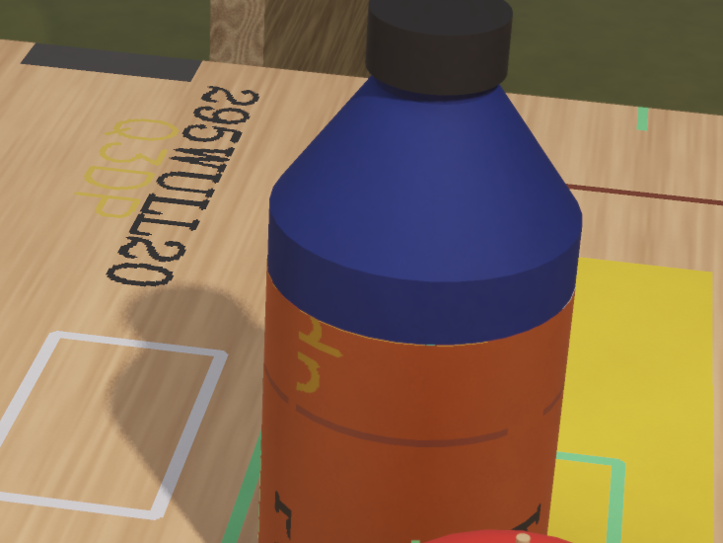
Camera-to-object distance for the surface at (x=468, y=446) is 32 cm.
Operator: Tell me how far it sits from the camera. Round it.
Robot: 32 cm.
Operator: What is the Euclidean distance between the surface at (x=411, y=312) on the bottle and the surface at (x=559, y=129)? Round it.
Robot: ~24 cm.
